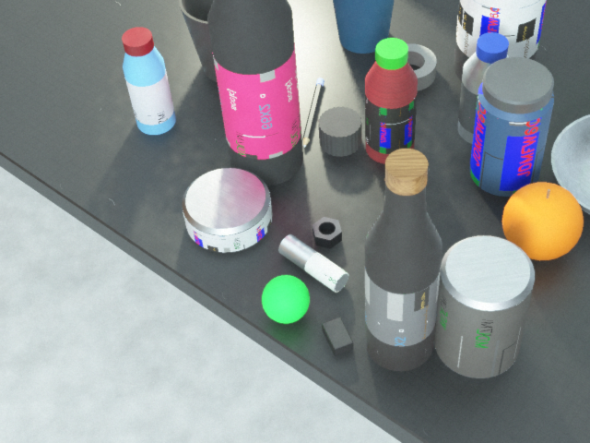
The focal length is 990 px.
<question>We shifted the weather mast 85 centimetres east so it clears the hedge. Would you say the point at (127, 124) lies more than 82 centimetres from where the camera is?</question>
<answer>yes</answer>
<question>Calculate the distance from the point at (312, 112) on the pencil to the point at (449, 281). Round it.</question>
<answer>about 34 centimetres</answer>
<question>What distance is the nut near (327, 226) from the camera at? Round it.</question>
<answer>about 96 centimetres</answer>
